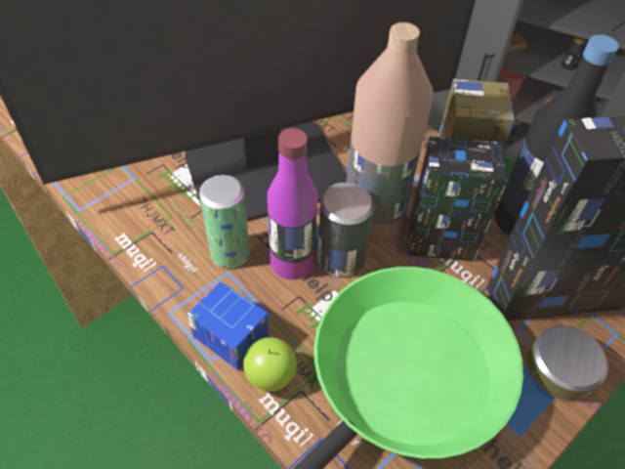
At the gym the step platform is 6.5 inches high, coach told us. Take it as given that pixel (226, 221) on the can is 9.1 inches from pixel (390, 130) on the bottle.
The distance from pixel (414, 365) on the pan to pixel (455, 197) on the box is 8.6 inches.
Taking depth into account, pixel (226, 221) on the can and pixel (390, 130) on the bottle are 9.1 inches apart.
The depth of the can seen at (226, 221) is 30.3 inches.
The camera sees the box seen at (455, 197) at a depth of 30.4 inches.
